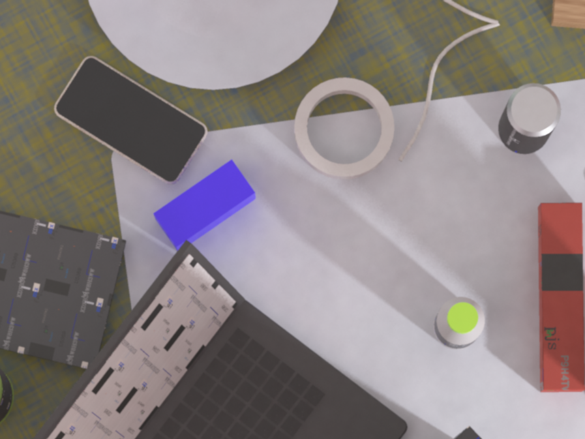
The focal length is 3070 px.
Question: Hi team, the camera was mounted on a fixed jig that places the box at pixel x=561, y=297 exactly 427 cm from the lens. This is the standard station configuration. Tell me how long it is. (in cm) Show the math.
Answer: Distance ~ 427.0 cm (as stated)
Edges: (559, 202), (562, 391)
Span in the image = sqrt((562 - 559)**2 + (391 - 202)**2) = 189 px
Physical span = distance * span in the image / focal length = 427.0 * 189 / 3070 = 26.3 cm
